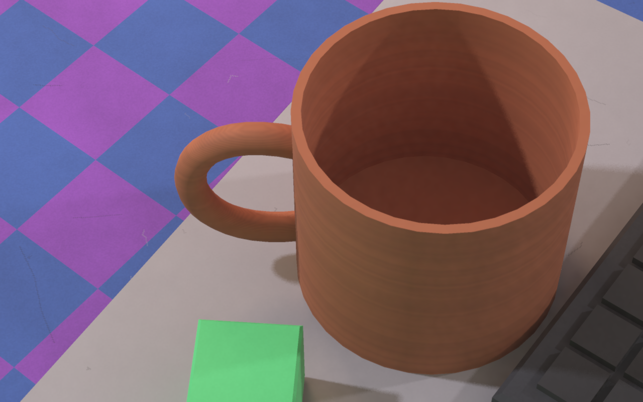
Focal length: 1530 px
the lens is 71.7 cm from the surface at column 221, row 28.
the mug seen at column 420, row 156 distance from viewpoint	66.4 cm
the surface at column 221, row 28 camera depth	71.7 cm
